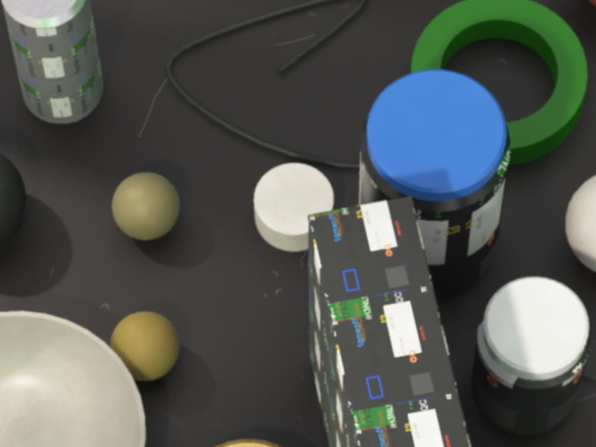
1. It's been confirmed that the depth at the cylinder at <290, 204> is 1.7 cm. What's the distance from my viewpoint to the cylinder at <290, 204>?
1.7 cm can't be right. It looks like about 1.67 m.
